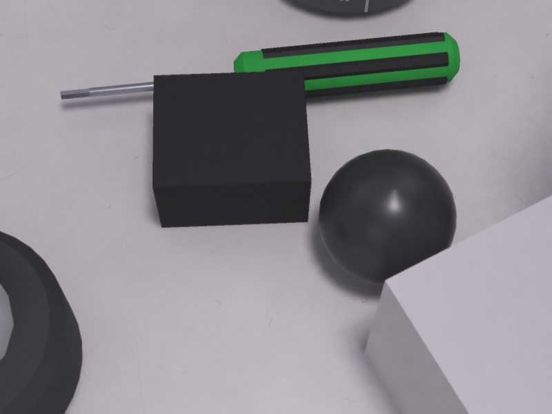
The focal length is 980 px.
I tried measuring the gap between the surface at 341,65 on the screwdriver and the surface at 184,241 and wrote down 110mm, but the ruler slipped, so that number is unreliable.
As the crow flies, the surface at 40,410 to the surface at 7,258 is 45mm.
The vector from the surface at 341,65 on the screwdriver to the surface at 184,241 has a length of 80mm.
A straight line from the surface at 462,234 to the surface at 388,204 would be 53mm long.
